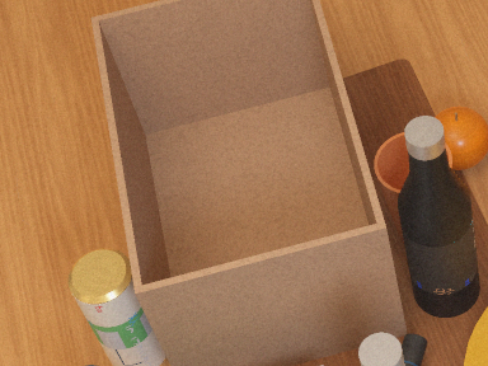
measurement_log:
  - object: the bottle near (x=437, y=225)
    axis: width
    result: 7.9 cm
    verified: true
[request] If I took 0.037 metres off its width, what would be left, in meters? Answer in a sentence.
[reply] That comes to 0.042 metres.
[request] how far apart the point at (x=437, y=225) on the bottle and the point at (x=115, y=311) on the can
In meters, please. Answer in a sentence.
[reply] It comes to 0.375 metres.
